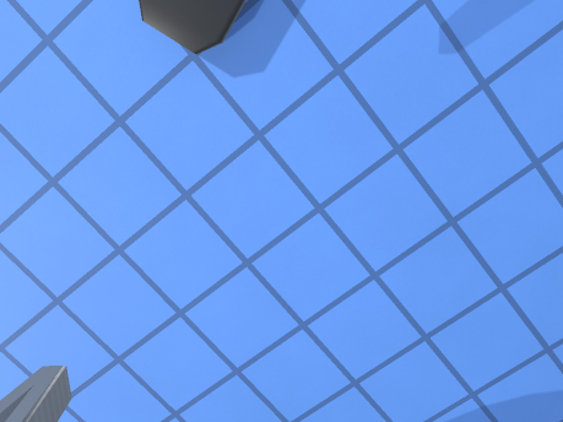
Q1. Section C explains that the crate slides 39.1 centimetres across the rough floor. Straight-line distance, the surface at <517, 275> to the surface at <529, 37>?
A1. ~7.2 centimetres.

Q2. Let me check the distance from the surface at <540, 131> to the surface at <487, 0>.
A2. ~4.1 centimetres.

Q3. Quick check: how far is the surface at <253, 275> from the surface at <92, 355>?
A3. ~6.4 centimetres.

